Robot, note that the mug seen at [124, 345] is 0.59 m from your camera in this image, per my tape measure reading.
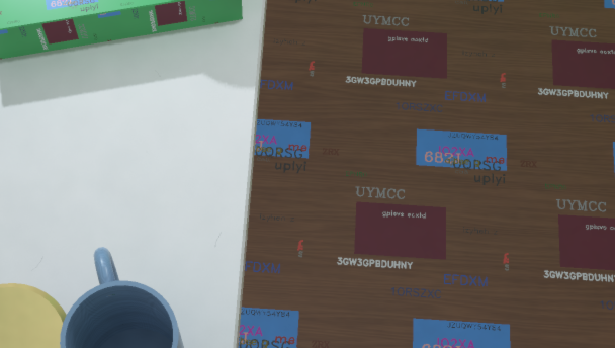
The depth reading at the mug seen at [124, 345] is 0.59 m.
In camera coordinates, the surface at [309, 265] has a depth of 1.26 m.
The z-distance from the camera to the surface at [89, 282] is 0.61 m.
